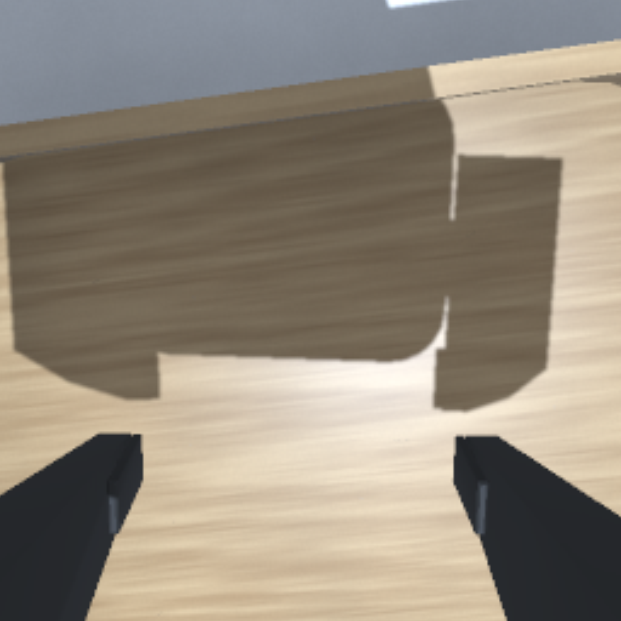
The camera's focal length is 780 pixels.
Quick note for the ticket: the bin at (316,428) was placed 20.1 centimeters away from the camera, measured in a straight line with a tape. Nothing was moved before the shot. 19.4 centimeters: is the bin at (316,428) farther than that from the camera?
yes

